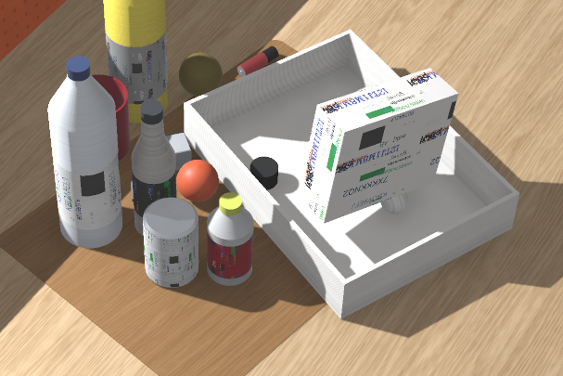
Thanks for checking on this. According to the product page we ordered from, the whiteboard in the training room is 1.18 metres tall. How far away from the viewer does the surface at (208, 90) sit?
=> approximately 2.34 metres
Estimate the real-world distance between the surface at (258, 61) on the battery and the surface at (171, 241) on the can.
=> approximately 0.46 metres
